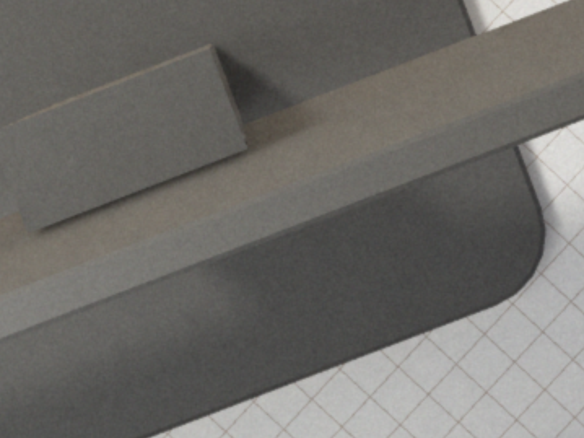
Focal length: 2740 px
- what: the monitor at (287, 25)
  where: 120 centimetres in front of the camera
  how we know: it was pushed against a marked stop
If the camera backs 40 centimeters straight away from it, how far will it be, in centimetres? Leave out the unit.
160

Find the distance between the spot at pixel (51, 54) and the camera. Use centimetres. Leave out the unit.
119.8

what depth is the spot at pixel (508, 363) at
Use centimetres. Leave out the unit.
122.6

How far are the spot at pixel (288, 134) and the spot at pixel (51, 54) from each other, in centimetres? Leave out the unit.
33.5

